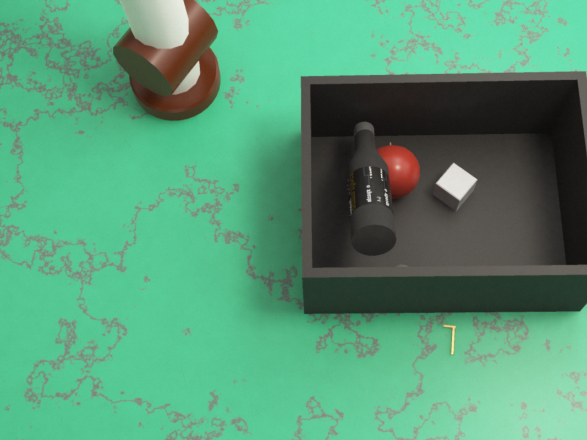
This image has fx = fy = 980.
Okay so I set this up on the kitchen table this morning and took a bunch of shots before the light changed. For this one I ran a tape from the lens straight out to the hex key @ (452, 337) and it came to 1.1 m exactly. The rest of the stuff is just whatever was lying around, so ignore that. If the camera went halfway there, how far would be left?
That would be 0.55 m.
